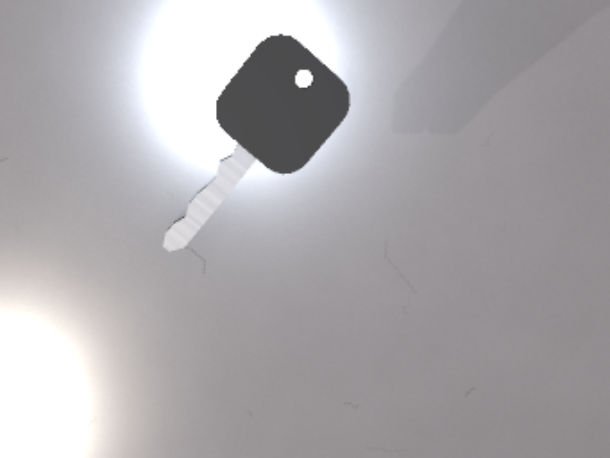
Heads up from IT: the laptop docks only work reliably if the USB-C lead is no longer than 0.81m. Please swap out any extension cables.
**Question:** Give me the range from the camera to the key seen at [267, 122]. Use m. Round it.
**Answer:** approx. 0.15m

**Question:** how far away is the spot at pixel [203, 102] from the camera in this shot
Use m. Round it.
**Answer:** approx. 0.15m

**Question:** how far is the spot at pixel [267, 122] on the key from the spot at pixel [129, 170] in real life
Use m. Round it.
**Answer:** approx. 0.03m

